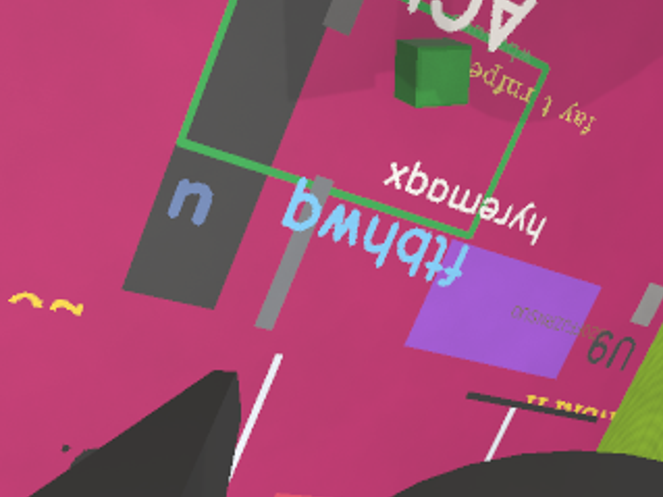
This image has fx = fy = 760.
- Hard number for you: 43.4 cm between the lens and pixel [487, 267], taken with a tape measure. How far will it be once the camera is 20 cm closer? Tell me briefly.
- That would be 23.4 cm.
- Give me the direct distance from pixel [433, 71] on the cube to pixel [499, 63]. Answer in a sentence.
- Measured point to point, pixel [433, 71] on the cube and pixel [499, 63] are 6 cm apart.
